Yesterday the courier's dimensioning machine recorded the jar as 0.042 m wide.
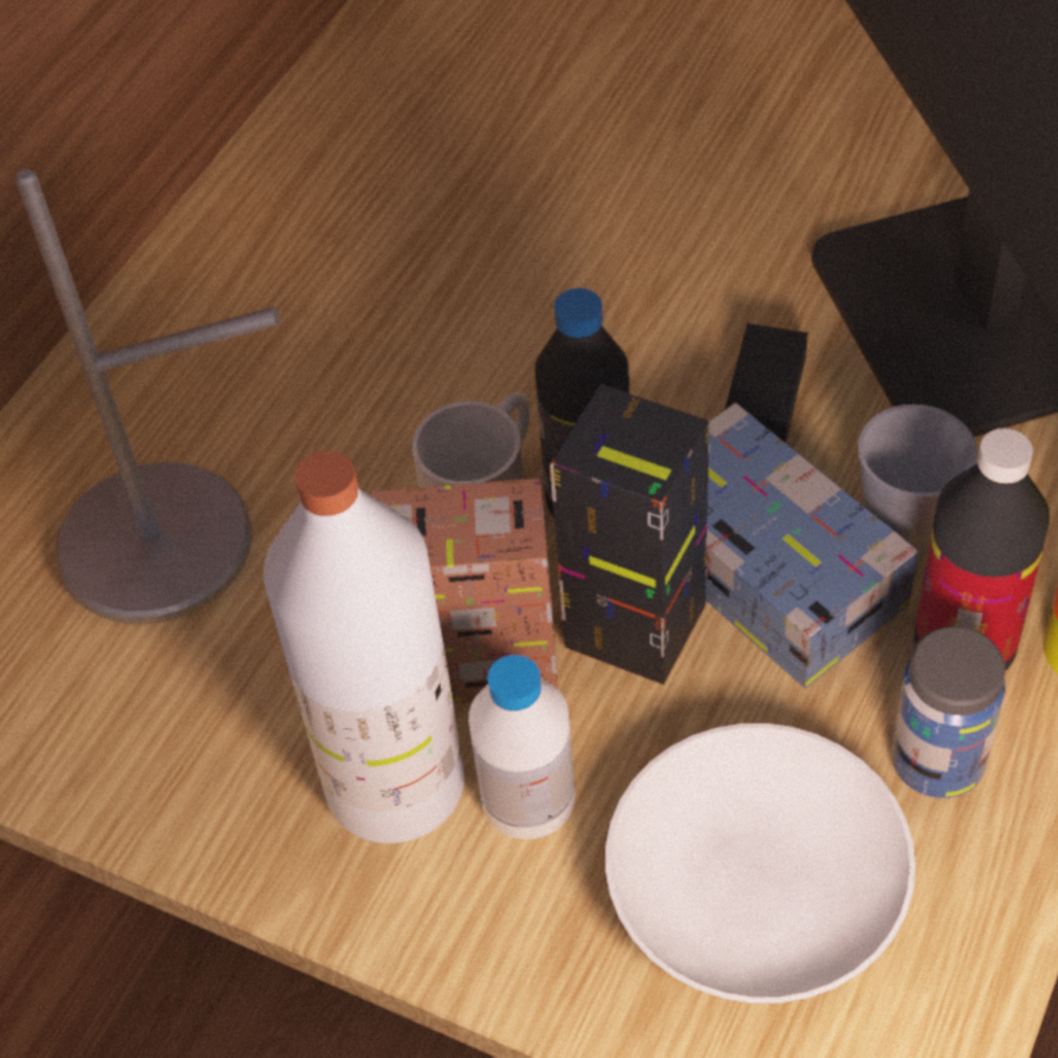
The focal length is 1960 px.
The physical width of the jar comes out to 0.042 m.
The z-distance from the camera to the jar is 0.826 m.
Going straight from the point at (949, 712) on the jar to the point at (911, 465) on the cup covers 0.183 m.
